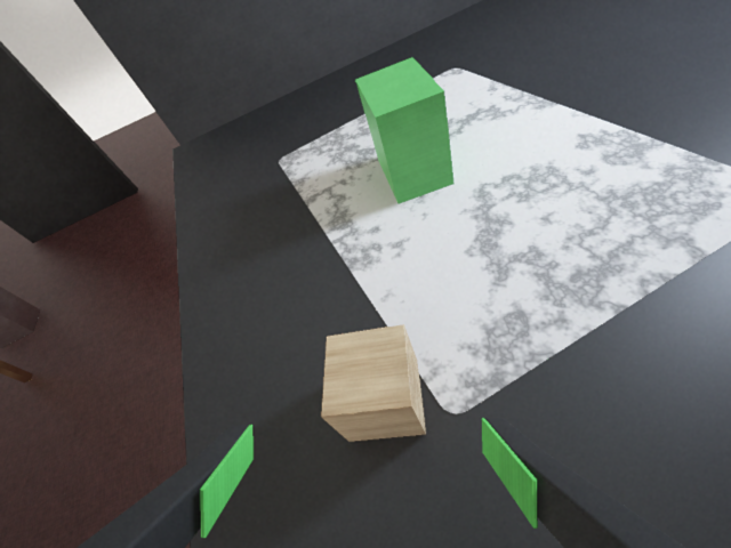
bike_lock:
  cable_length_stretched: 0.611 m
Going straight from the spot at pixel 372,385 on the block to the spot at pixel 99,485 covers 1.65 m.
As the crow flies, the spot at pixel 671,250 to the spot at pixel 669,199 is 0.055 m.
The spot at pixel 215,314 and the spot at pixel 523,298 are 0.271 m apart.
